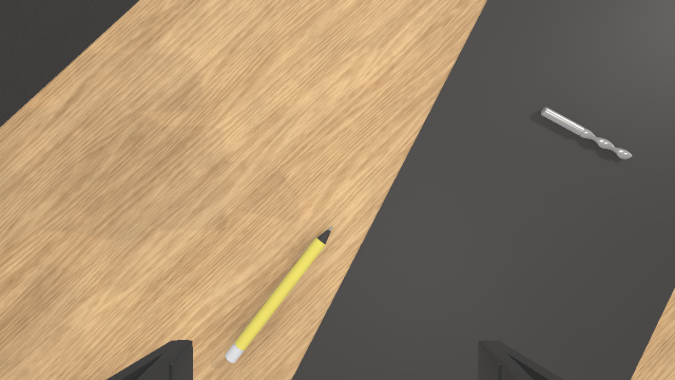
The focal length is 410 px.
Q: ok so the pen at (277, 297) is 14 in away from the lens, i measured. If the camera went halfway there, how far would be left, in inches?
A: 7 in
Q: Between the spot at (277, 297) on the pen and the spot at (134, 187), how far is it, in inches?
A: 6.3 in
